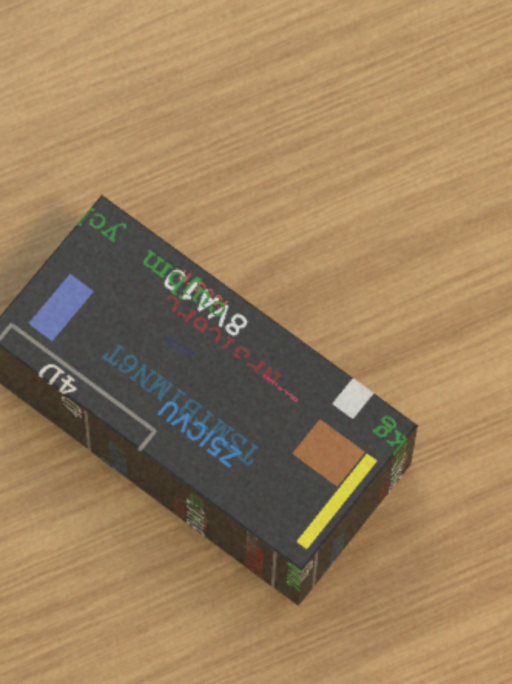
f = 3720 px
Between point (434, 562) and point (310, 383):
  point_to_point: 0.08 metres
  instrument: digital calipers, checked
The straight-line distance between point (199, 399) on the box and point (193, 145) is 0.12 metres.
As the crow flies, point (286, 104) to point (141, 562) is 0.18 metres.
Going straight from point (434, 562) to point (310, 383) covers 0.08 metres.
